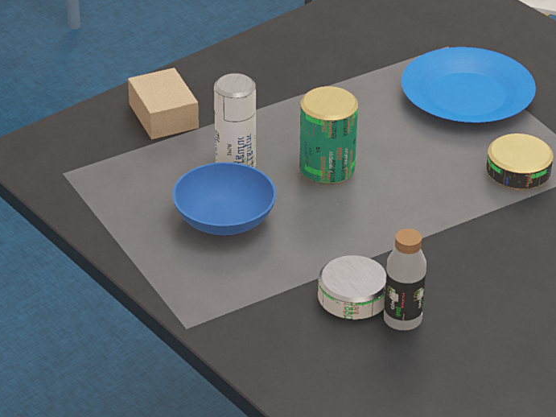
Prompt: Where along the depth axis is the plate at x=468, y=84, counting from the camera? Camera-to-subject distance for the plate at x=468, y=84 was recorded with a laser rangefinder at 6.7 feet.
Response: From what you told me, 6.7 feet.

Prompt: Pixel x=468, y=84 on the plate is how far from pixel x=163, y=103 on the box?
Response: Straight line: 1.3 feet.

